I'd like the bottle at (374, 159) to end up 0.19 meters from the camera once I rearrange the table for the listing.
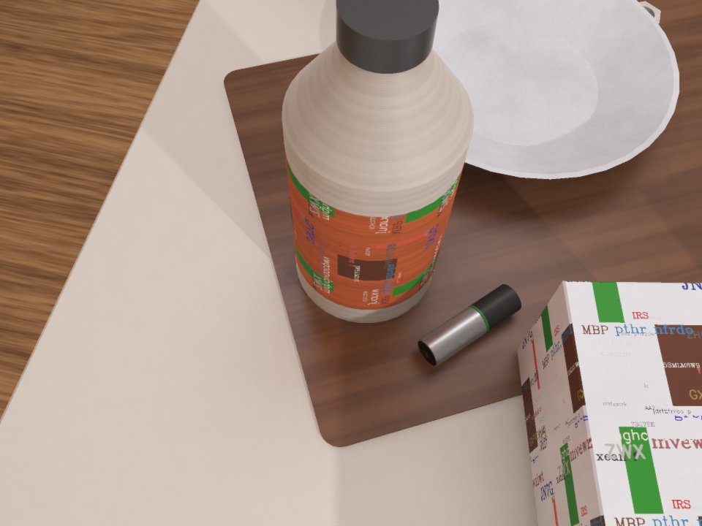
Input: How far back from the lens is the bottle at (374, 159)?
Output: 0.218 meters.
